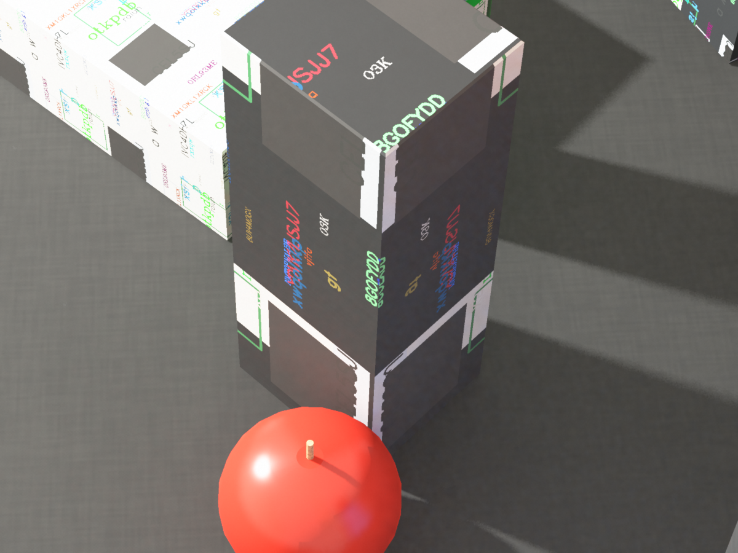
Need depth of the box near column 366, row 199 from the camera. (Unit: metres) 0.621 metres
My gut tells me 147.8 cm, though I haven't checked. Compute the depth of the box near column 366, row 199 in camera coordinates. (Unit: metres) 0.621 metres
